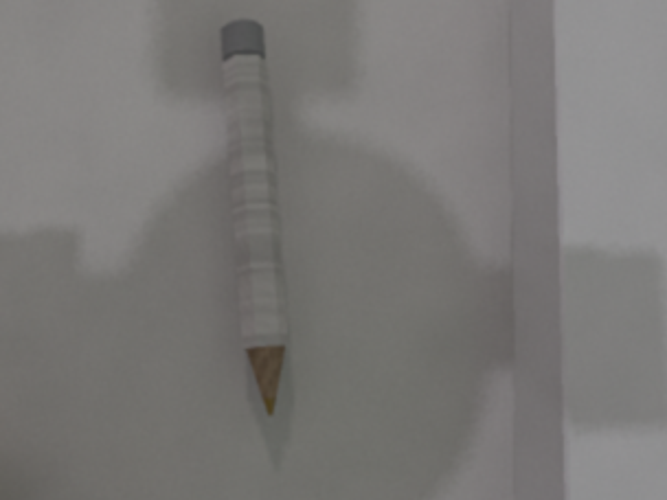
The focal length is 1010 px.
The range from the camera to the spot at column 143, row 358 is 0.225 m.
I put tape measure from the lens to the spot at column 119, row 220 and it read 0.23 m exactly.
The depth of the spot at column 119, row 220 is 0.23 m.
